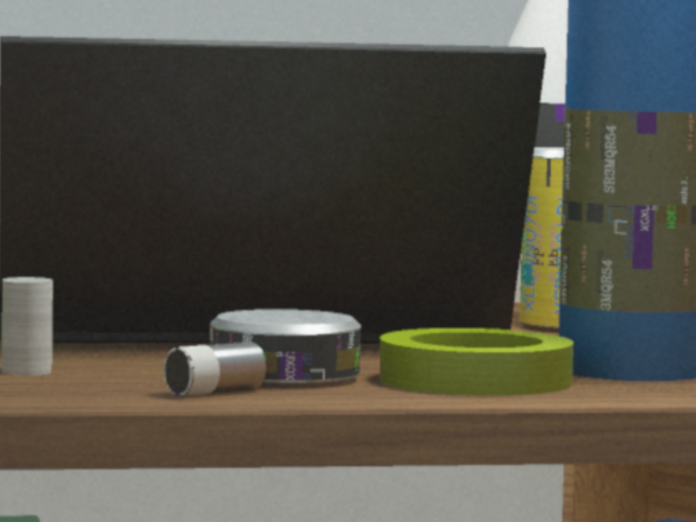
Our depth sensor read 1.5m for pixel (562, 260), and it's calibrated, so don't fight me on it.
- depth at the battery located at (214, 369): 1.37m
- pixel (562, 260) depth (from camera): 1.5m
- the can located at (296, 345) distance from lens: 1.4m
